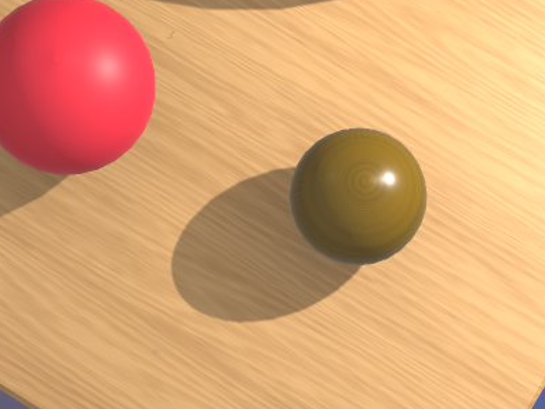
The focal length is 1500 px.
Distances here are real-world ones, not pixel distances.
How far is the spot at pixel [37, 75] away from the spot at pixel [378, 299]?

Roughly 15.9 cm.

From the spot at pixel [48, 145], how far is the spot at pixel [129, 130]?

Roughly 3 cm.

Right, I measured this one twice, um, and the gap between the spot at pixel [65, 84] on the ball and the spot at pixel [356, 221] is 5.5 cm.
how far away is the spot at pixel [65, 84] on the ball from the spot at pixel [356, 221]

5.5 cm.

